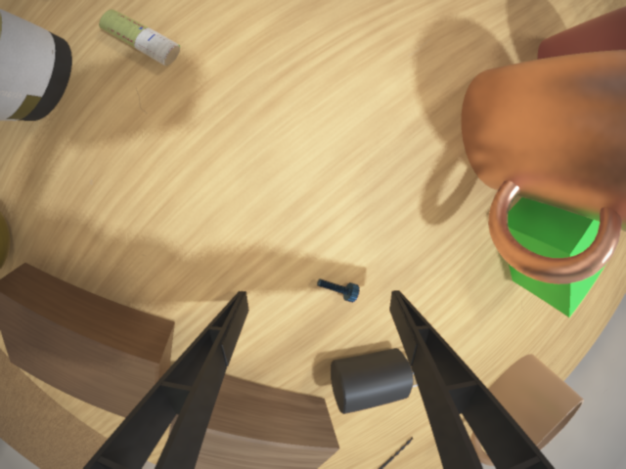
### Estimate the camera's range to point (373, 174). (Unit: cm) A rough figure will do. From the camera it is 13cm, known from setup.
13cm

